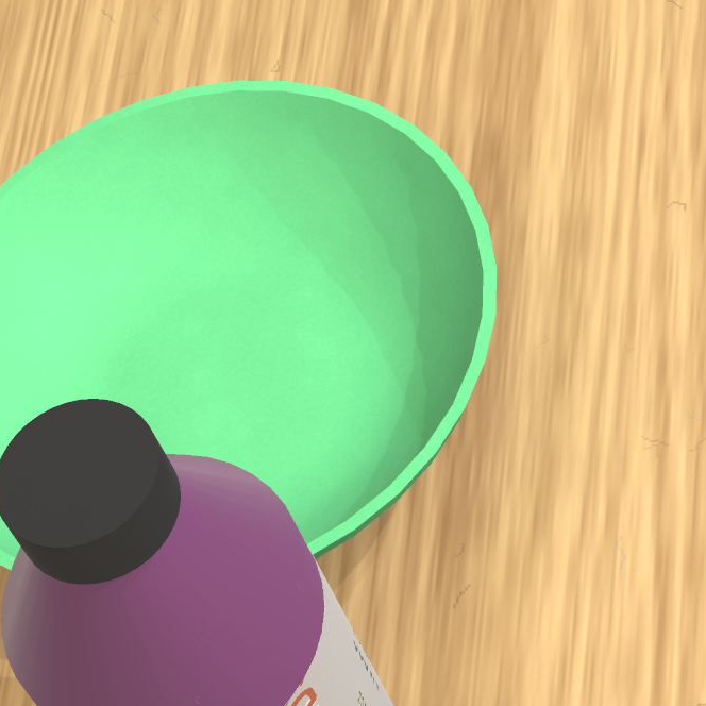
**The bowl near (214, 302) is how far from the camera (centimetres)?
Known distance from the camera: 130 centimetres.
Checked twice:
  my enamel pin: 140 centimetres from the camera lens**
130

